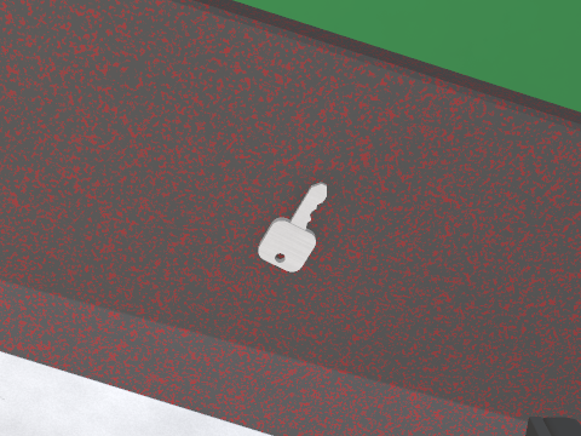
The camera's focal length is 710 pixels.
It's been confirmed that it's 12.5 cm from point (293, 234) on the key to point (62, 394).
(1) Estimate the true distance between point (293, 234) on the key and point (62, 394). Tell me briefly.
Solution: It's 12.5 cm, as stated.
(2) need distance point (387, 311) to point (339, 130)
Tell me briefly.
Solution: It comes to 7.8 cm.
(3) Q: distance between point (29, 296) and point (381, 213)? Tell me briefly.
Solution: It comes to 14.2 cm.
